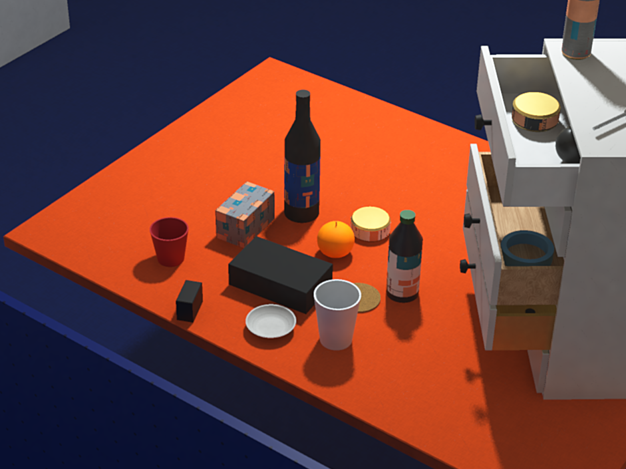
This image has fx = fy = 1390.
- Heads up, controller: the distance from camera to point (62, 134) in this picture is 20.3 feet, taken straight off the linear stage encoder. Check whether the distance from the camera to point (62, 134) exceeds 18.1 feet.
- yep
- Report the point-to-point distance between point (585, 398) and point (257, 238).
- ~3.1 feet
